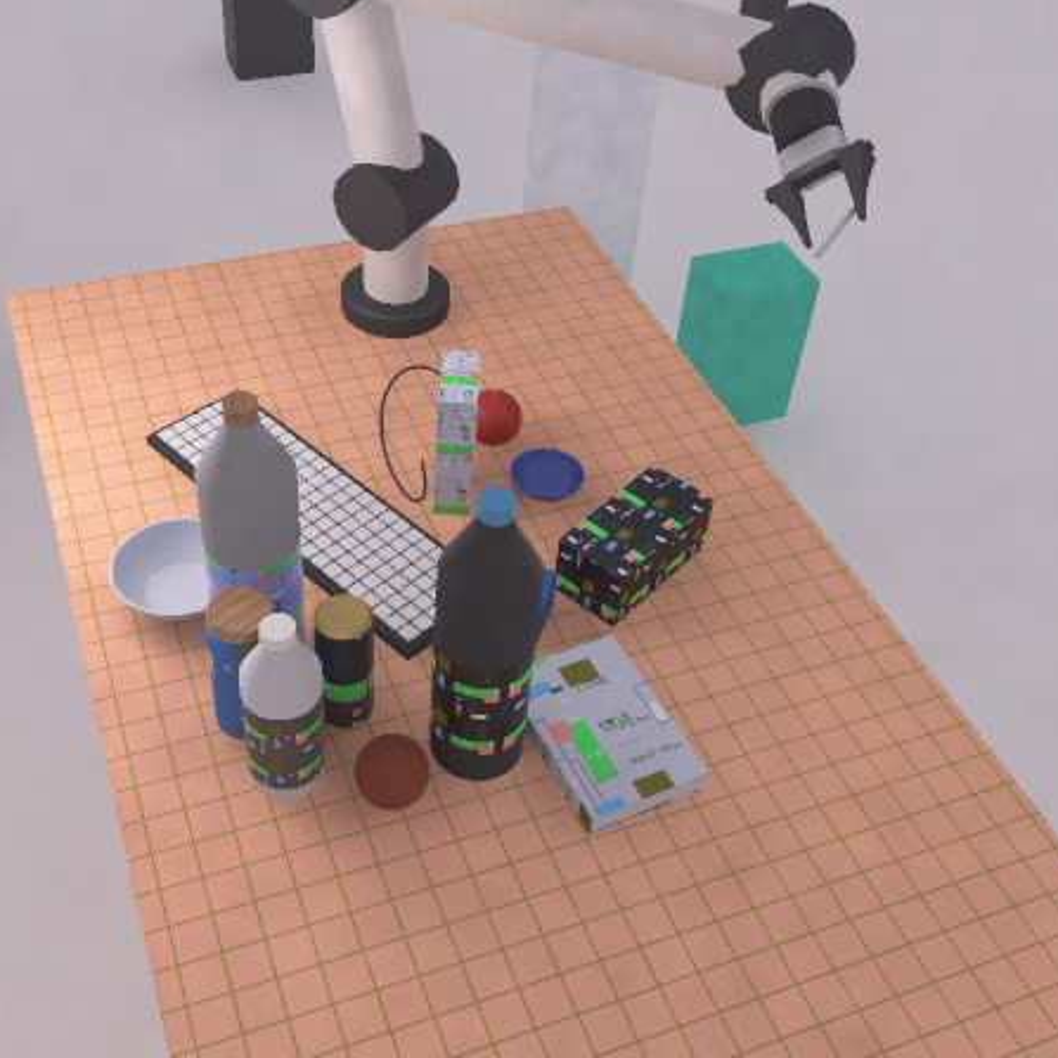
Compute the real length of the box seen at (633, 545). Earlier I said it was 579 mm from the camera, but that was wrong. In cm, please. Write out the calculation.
Distance from the camera ~ 141.6 cm
Edge pixels: (570, 597), (694, 487)
Size in the image = sqrt((694 - 570)**2 + (597 - 487)**2) = 166 px
Focal length ~ 1370 px
Physical size = distance from the camera * size in the image / focal length = 141.6 * 166 / 1370 = 17.2 cm
